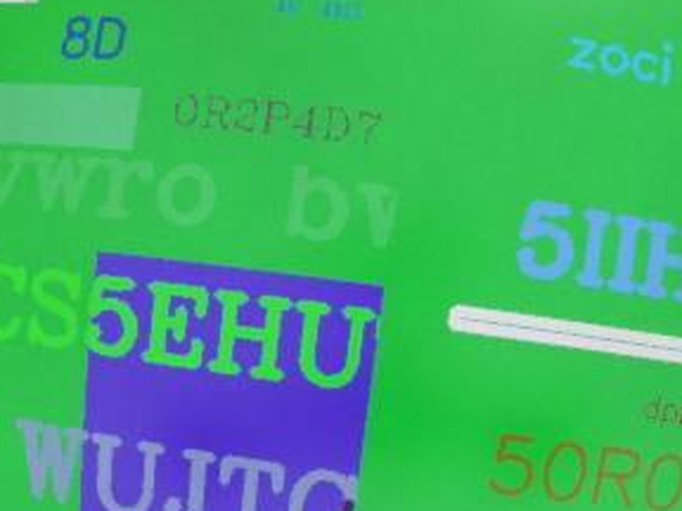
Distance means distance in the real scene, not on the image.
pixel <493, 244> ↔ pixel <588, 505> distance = 2.4 in.
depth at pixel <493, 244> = 6.1 in.
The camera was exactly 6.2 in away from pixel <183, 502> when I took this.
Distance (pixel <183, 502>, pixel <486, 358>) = 2.9 in.
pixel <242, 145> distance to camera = 6.2 in.
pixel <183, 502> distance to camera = 6.2 in.
